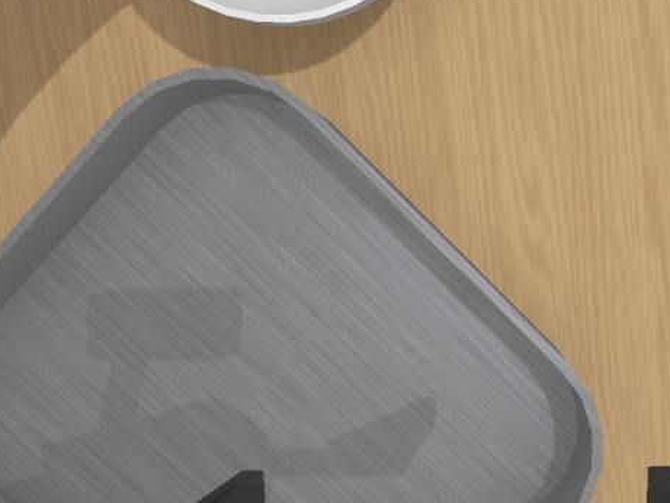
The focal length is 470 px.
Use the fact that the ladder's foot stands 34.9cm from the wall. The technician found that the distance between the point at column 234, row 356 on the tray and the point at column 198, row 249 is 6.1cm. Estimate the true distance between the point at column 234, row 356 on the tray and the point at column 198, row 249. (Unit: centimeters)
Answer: 6.1cm
